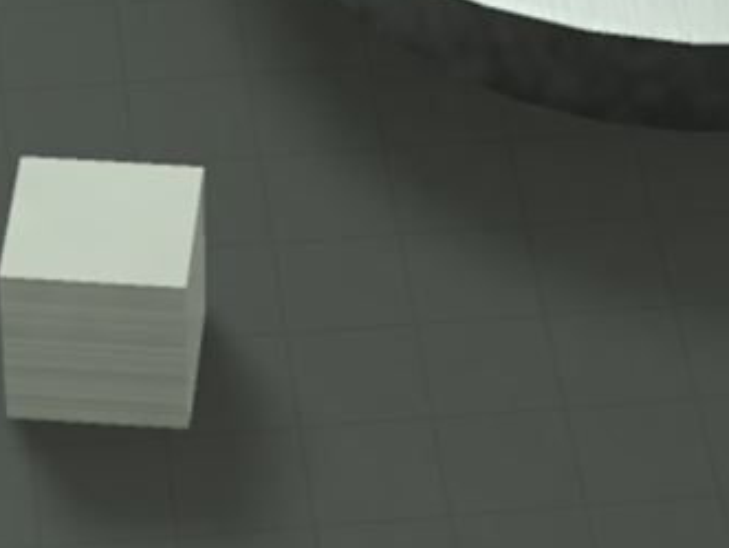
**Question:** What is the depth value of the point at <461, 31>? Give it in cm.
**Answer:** 85.4

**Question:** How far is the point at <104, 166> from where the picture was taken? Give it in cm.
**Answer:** 80.7

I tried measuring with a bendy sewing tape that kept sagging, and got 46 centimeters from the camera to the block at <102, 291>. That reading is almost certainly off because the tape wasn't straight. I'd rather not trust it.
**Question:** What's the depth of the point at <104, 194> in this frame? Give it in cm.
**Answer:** 80.1

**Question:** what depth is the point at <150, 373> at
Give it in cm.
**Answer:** 80

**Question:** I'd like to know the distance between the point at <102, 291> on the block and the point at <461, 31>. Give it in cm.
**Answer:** 10.9

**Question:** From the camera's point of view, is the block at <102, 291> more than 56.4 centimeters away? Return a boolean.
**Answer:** True

